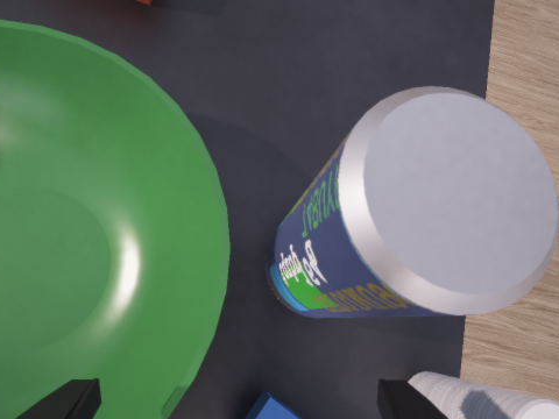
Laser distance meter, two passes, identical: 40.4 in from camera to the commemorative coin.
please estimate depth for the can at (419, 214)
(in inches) 3.5
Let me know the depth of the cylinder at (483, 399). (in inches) 6.1
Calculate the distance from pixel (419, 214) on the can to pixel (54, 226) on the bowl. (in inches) 6.9
